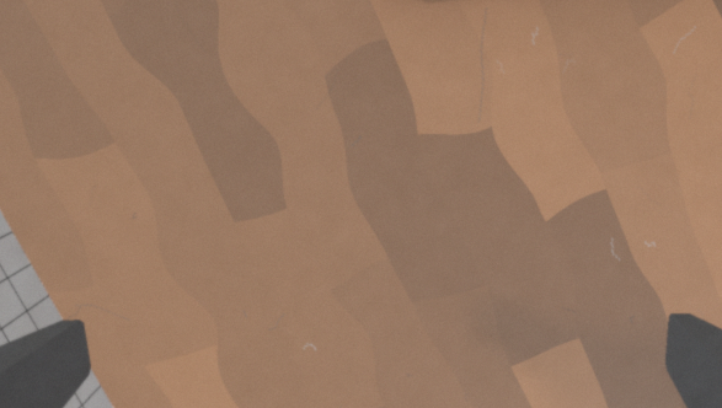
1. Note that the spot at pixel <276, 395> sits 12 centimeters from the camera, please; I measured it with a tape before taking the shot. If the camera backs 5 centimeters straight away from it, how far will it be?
17 centimeters
